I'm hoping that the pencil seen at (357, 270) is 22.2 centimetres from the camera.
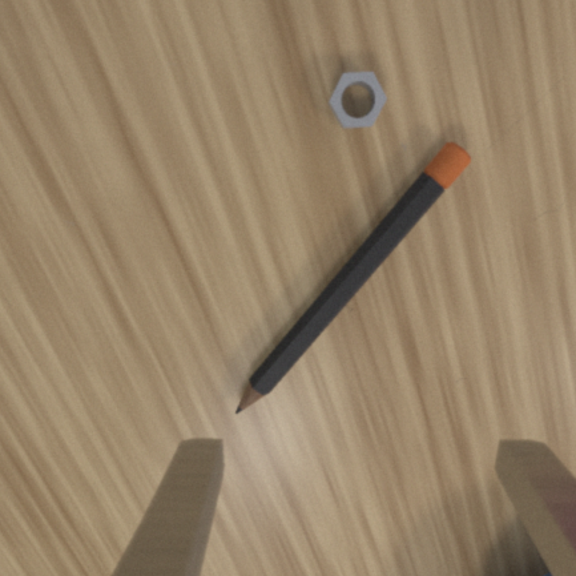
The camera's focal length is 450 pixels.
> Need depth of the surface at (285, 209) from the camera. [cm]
Close to 16.4 centimetres.
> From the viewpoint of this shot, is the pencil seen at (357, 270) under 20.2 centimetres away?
Yes
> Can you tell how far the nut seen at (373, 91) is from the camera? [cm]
That's 14.5 centimetres.
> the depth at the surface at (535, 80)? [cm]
About 15 centimetres from the camera.
